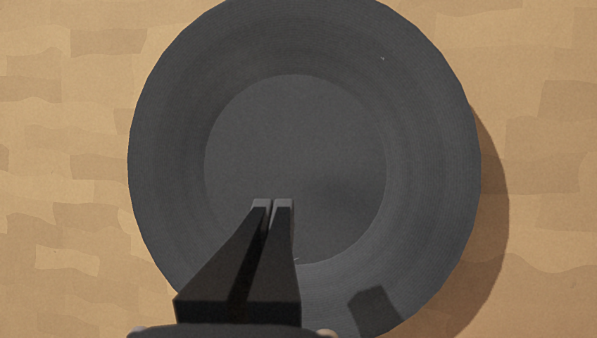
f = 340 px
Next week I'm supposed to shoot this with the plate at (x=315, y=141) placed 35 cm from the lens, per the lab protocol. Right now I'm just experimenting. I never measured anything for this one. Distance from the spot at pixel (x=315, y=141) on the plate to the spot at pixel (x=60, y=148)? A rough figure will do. 18 cm
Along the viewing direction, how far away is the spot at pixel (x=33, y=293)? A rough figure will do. 24 cm
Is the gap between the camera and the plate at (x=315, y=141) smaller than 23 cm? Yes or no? yes
